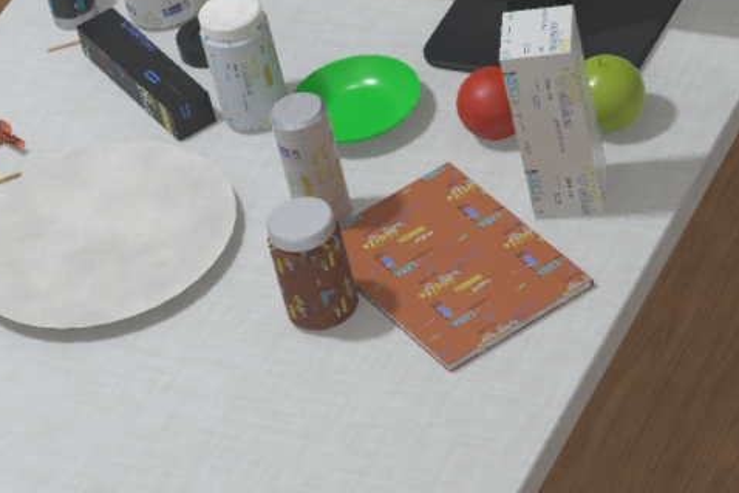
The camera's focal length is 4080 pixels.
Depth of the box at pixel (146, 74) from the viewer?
About 3.95 m.
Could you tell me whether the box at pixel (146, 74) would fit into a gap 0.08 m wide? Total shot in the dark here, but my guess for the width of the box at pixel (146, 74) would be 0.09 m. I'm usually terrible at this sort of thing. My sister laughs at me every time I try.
Yes.
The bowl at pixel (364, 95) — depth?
About 3.91 m.
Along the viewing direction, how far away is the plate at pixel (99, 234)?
About 3.83 m.
